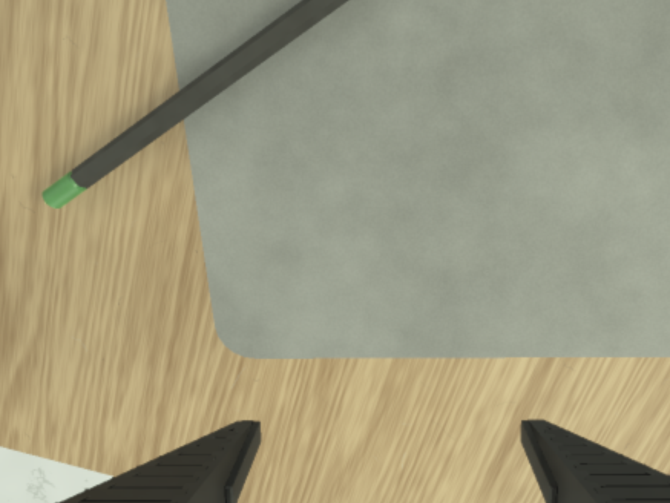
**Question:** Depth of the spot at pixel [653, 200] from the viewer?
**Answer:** 0.179 m

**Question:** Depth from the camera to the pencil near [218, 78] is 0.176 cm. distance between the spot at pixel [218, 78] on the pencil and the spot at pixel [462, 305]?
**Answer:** 0.115 m

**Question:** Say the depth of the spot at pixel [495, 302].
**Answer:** 0.2 m

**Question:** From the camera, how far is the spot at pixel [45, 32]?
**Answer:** 0.186 m

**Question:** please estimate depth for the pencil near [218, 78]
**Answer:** Roughly 0.176 m. The 0.176 cm figure must have the wrong number or unit.

